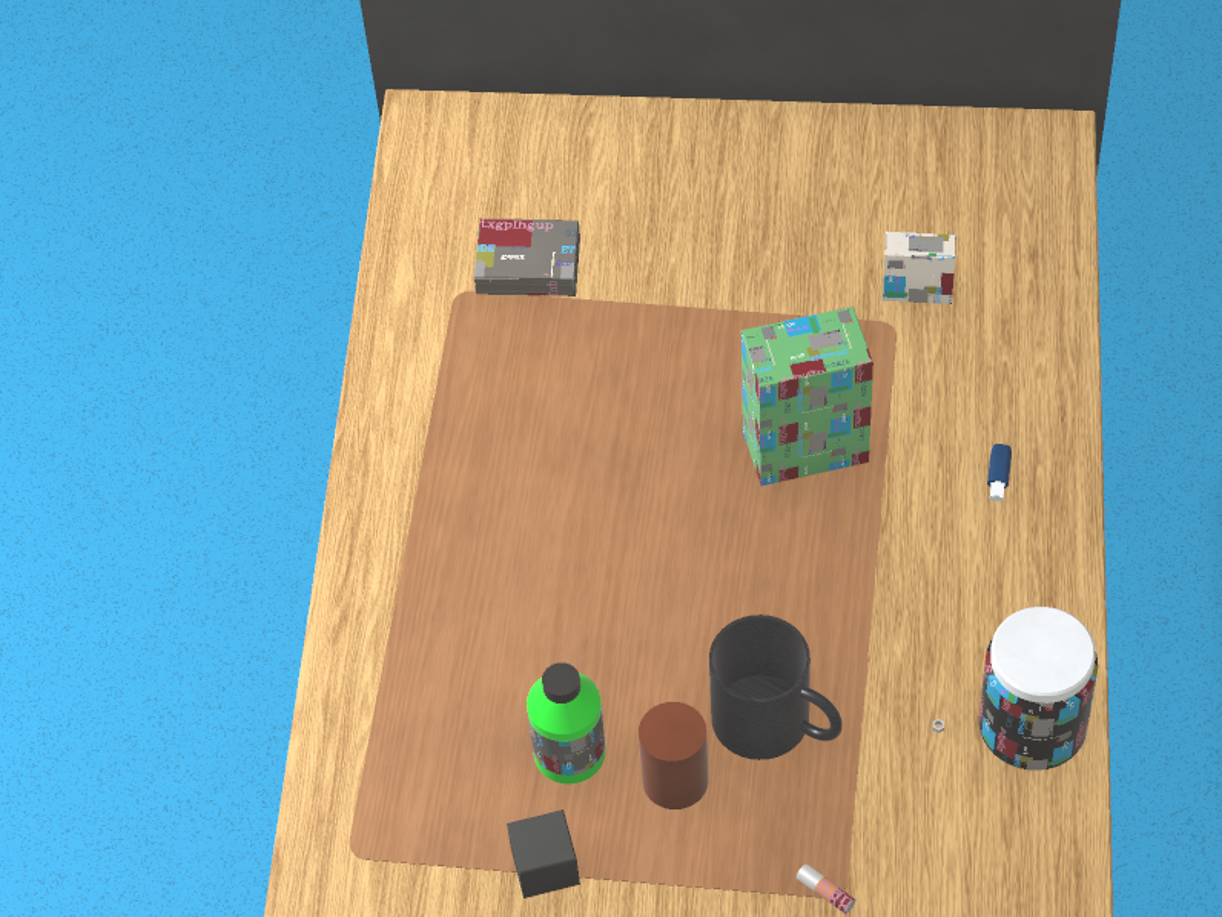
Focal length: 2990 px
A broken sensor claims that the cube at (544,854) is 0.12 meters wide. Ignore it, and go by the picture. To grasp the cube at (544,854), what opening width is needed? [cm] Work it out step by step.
Distance ≈ 235.6 cm
Opposite edges: (514, 861), (573, 846)
Span in the image = √((573 - 514)² + (861 - 846)²) = 61 px
True span = distance × span in the image / focal length = 235.6 × 61 / 2990 = 4.8 cm
